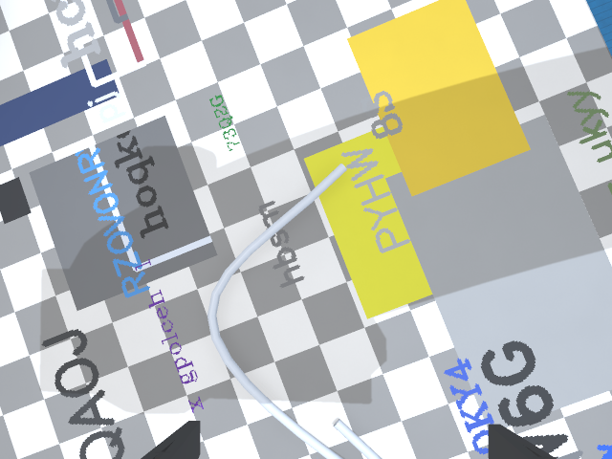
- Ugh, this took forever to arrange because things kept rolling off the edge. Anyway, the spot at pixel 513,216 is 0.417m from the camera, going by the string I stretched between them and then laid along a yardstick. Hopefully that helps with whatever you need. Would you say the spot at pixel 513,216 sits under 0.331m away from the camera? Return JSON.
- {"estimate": false}
